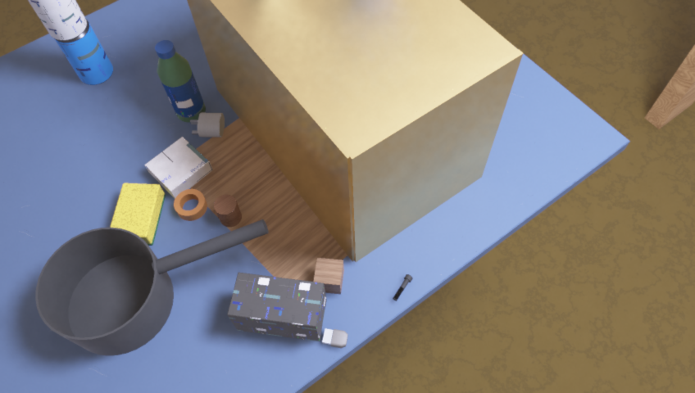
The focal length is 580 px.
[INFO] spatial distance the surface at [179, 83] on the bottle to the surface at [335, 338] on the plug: 19.7 inches
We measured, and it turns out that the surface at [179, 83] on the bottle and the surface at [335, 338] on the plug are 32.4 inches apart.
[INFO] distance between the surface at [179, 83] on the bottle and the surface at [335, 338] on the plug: 32.4 inches
